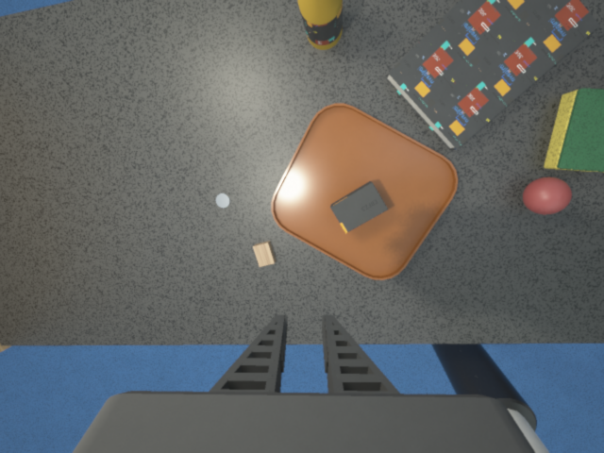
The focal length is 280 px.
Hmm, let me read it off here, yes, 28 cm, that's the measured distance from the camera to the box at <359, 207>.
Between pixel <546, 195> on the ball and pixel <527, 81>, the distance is 10 cm.
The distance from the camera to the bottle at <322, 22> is 23 cm.
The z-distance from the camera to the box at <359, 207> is 28 cm.
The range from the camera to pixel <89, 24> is 31 cm.
